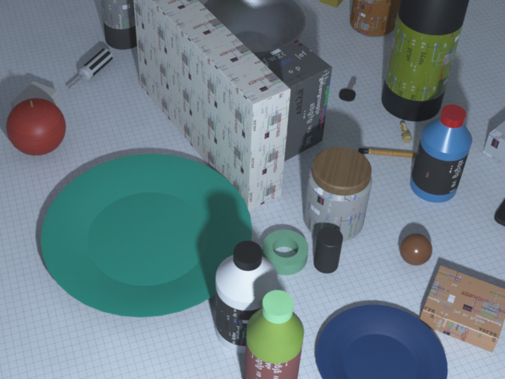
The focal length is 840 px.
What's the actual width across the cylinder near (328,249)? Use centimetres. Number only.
3
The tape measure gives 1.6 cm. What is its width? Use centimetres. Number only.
1.6
